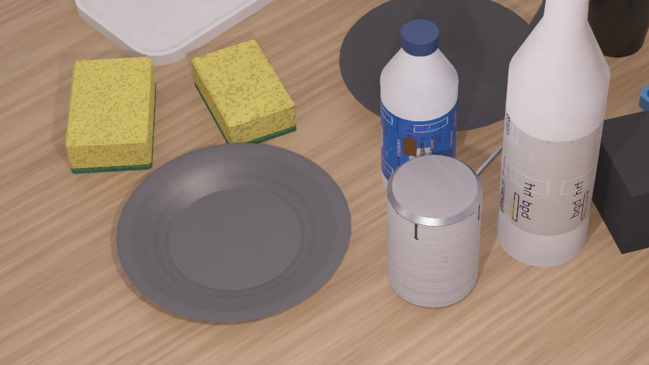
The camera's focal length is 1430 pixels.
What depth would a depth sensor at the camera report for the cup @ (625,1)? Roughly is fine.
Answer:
129 centimetres
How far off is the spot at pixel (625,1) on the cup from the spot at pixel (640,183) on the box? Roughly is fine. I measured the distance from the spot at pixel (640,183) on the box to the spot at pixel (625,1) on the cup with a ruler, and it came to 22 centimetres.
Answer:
22 centimetres
